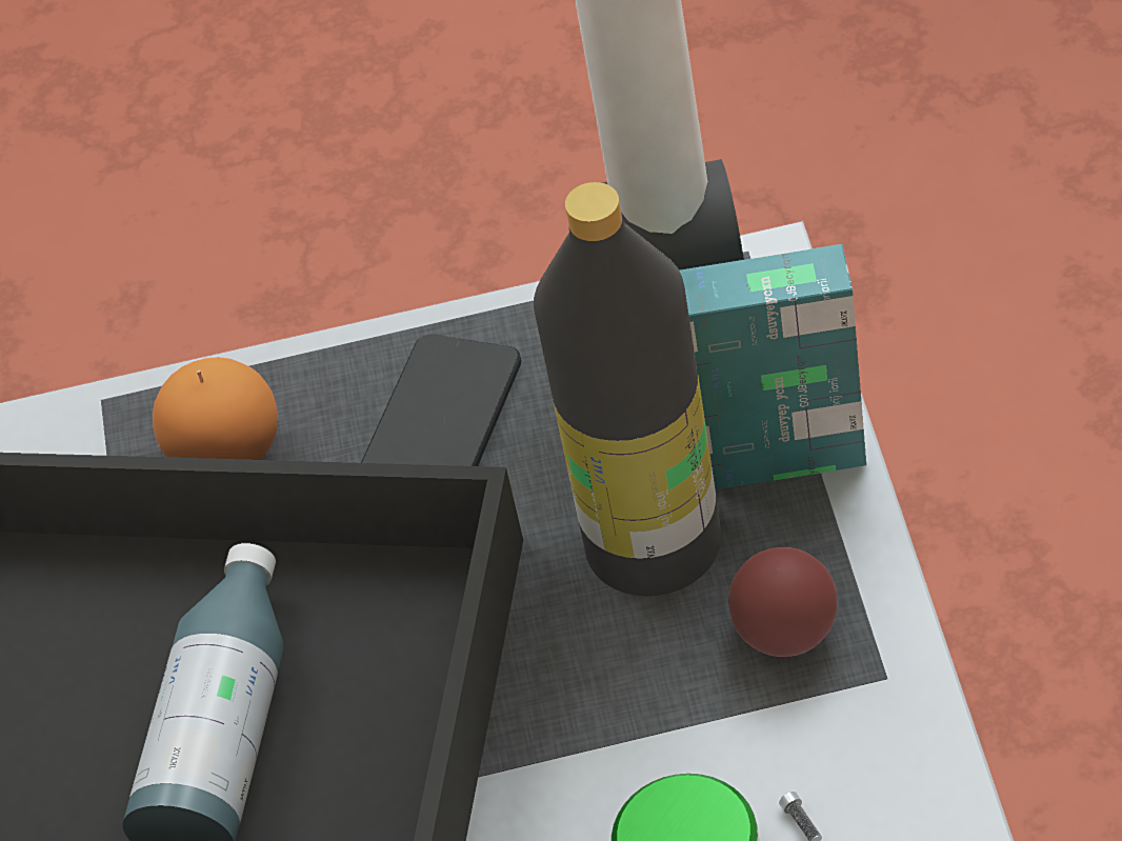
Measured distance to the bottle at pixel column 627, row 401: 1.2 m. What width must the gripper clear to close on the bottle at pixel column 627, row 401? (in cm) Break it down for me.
Distance from the camera ≈ 120.0 cm (given)
Edges: (553, 403), (697, 374)
Apparent size = √((697 - 553)² + (403 - 374)²) = 147 px
Focal length ≈ 2800 px
Actual size = distance from the camera × apparent size / focal length = 120.0 × 147 / 2800 = 6.3 cm
